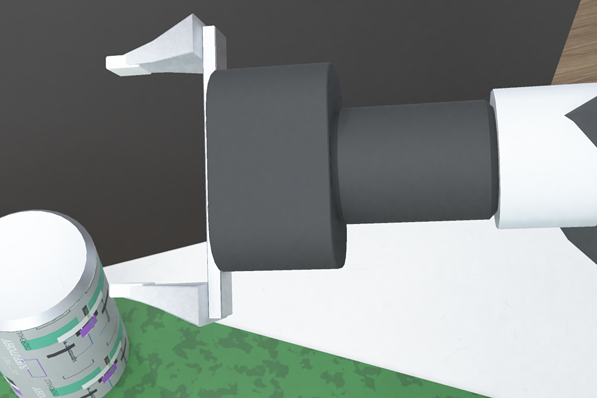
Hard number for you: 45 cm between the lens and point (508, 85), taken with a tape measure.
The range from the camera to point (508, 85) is 45 cm.
